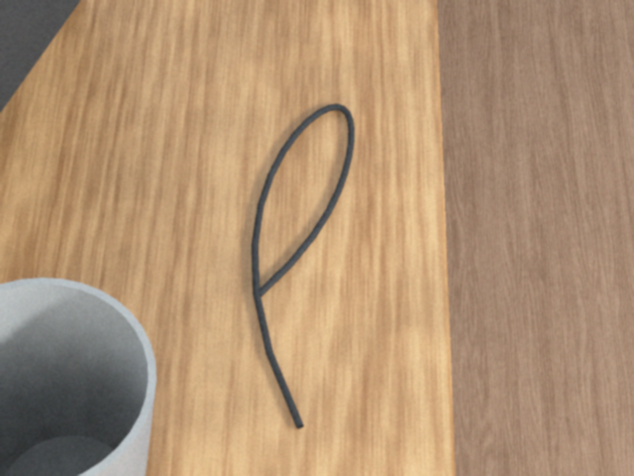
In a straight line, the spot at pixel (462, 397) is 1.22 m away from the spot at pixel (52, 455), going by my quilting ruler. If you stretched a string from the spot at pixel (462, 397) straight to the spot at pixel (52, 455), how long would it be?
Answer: 1.22 m
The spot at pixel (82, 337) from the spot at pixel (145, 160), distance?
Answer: 0.224 m
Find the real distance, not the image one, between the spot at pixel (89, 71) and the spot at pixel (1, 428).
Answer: 0.306 m
